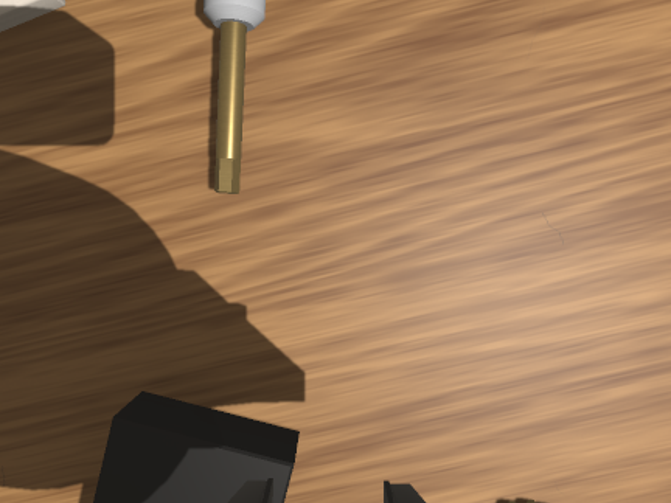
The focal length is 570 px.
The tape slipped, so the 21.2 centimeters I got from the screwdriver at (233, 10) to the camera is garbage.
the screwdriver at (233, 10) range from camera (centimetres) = 16.2
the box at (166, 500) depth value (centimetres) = 16
